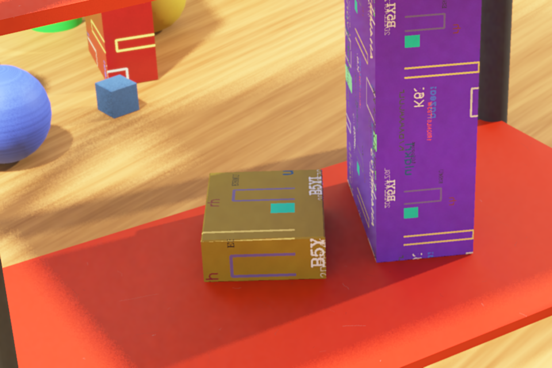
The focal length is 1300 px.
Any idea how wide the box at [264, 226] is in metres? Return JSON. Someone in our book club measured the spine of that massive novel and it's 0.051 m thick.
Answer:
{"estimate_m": 0.068}
